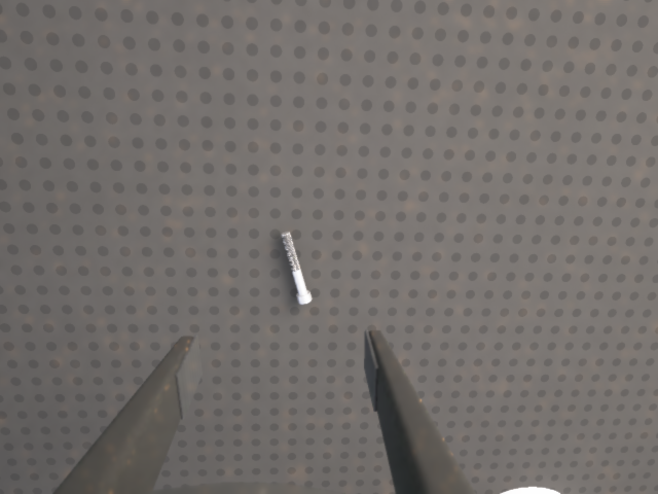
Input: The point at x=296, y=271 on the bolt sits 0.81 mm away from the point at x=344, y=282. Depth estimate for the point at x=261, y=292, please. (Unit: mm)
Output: 232 mm
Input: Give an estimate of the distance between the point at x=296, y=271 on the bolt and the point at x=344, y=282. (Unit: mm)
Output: I think there's been a mix-up: it looks like 29 mm, not 0.81 mm.
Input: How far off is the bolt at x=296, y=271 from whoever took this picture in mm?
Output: 223 mm
